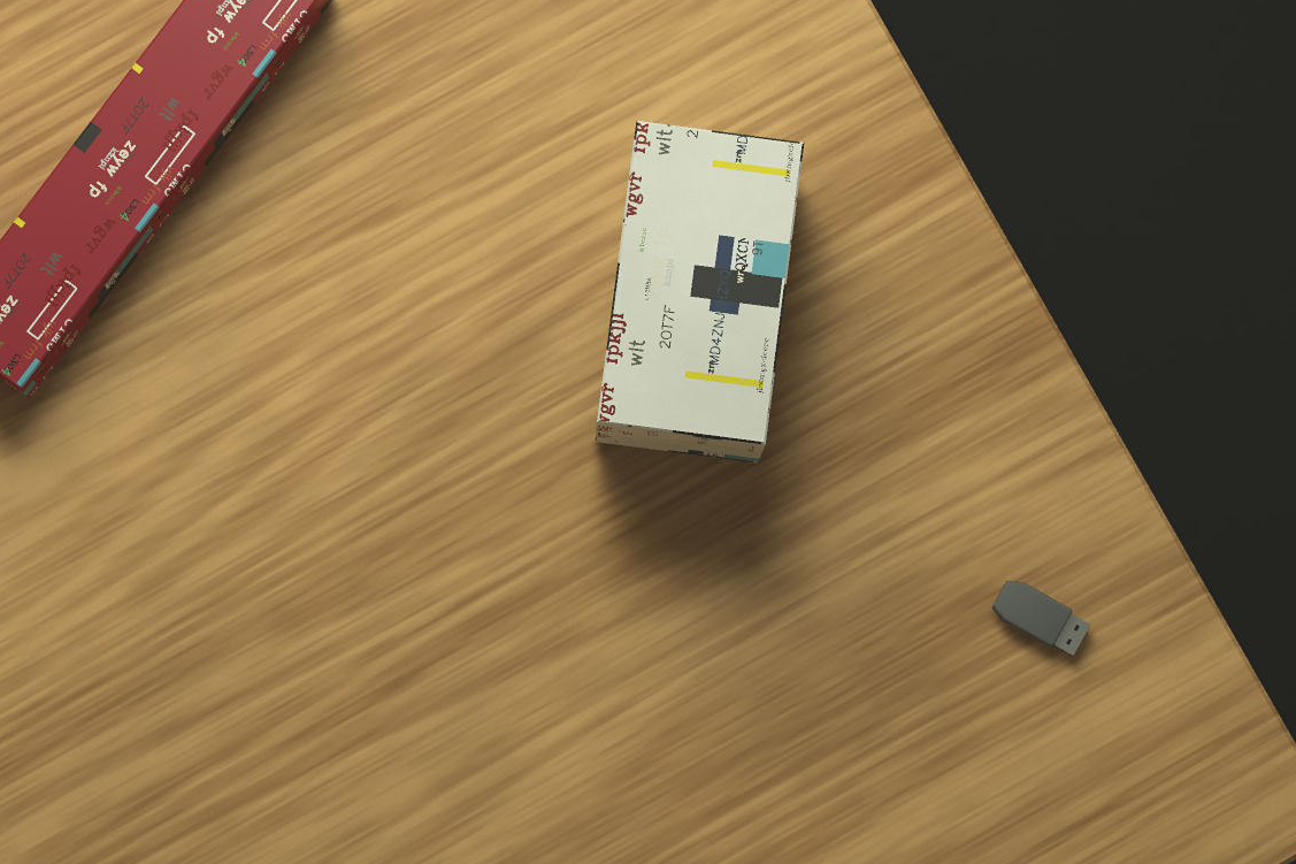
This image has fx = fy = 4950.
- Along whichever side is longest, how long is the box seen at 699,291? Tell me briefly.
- About 0.13 m, I think.
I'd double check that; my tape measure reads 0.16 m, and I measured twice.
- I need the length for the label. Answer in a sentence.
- It's 0.16 m long.
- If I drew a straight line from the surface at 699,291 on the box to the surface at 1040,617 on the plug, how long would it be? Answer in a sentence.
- I get 0.24 m.
